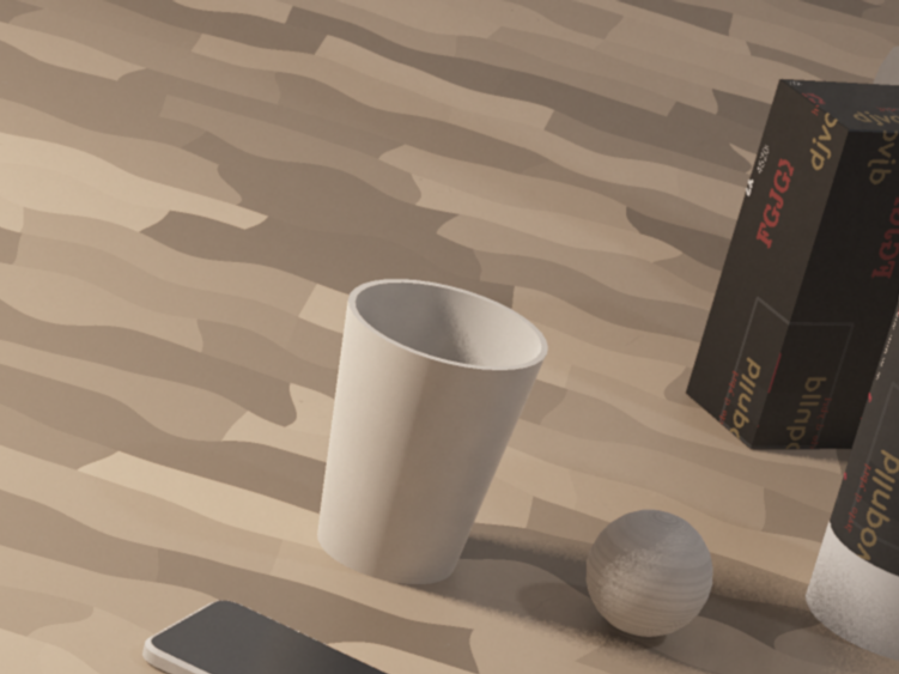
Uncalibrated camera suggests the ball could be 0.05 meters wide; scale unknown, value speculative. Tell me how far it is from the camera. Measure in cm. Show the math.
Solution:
True span ≈ 5.5 cm
Opposite edges: (587, 572), (711, 572)
Span in pixels = 711 - 587 = 124 px
Focal length ≈ 4340 px
Distance from the camera = focal length × true span / span in pixels = 4340 × 5.5 / 124 = 192.5 cm
